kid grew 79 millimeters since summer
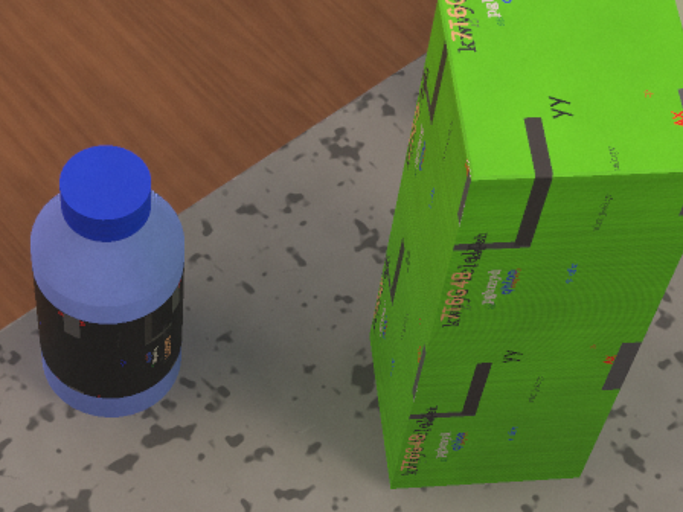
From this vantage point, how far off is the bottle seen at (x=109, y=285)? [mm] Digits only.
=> 597
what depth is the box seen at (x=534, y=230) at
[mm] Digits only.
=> 522
